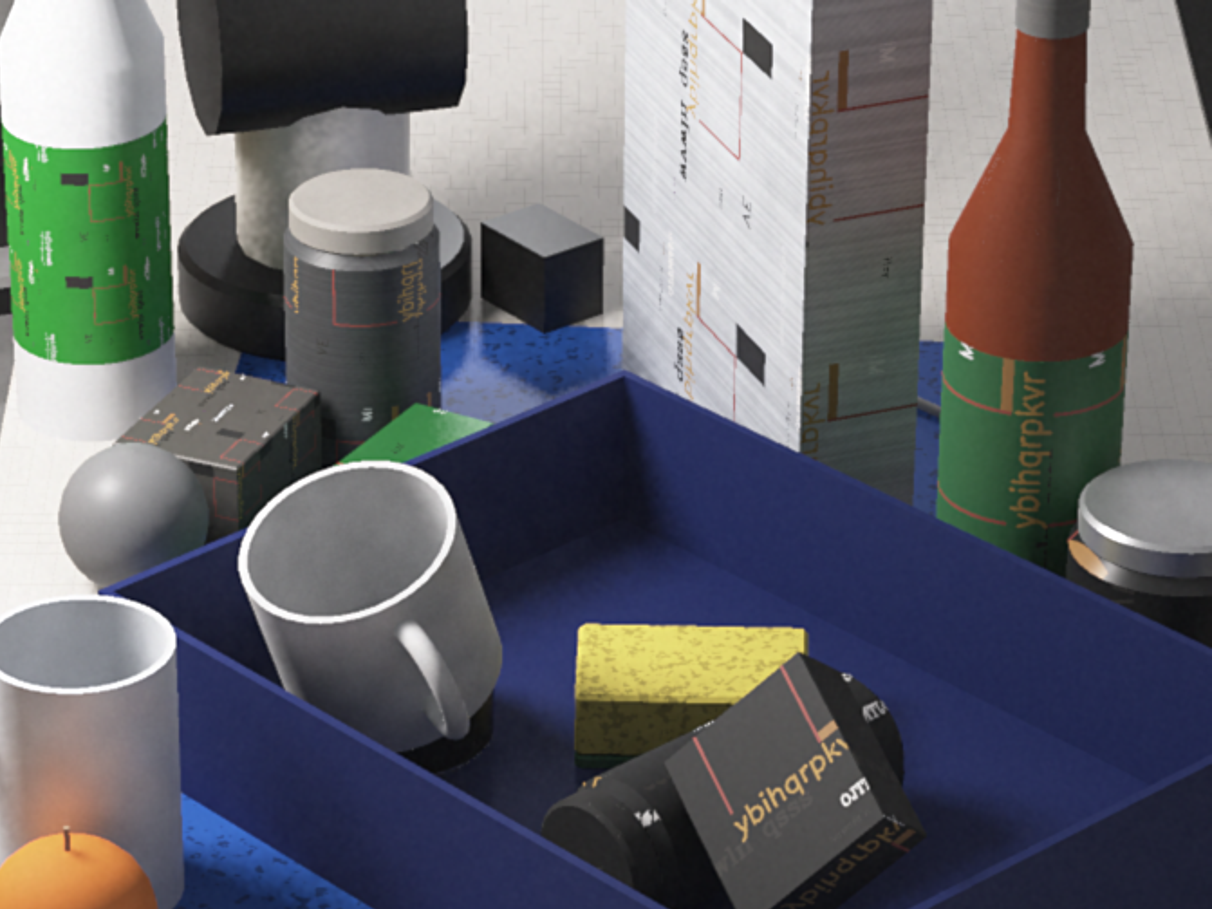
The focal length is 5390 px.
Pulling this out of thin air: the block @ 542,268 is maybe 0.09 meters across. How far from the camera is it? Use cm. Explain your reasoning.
Physical span ≈ 6.0 cm
Opposite edges: (481, 268), (602, 268)
Span in pixels = 602 − 481 = 121 px
Distance = focal length × physical span ÷ span in pixels = 5390 × 6.0 ÷ 121 = 267.3 cm
